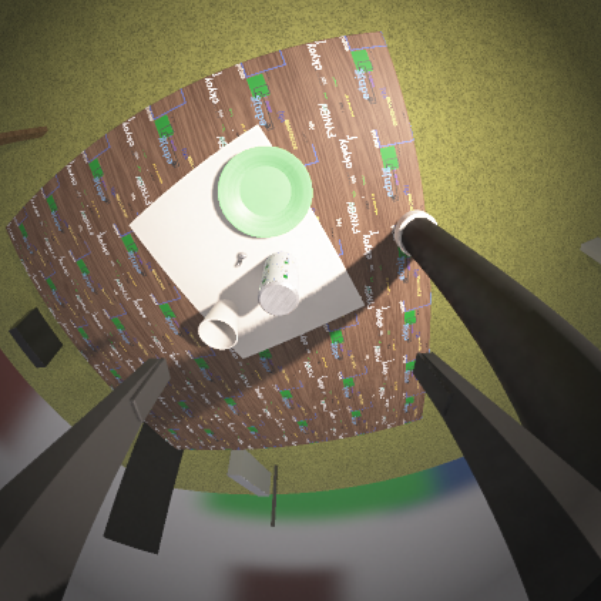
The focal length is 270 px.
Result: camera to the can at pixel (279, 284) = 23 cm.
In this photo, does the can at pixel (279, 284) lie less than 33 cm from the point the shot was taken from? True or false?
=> True.
